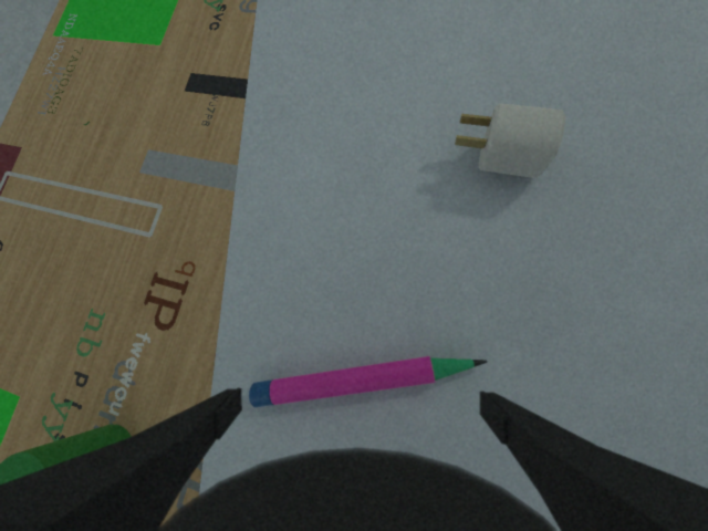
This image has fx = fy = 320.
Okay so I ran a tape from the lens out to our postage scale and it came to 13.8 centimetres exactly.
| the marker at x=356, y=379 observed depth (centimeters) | 16.5 |
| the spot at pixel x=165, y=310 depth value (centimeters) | 20.8 |
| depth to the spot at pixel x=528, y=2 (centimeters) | 20.5 |
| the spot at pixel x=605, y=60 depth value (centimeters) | 18.9 |
